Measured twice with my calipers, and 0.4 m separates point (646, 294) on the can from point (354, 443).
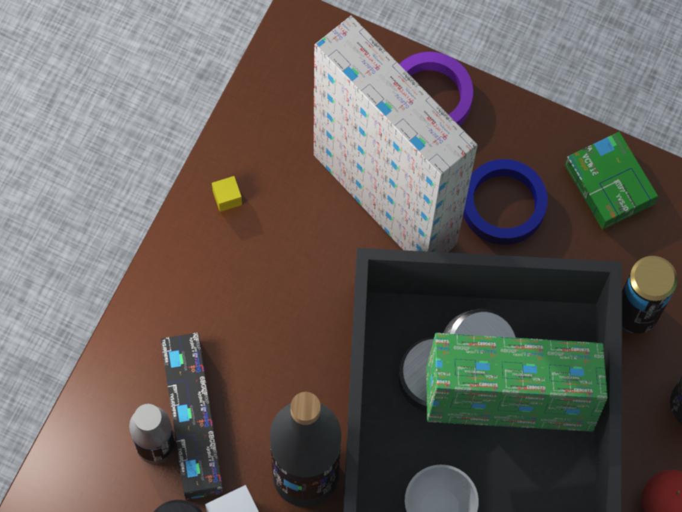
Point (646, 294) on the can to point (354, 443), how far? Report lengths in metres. 0.4 m
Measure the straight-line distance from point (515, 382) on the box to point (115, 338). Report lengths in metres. 0.5 m
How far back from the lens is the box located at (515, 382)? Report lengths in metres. 2.4 m
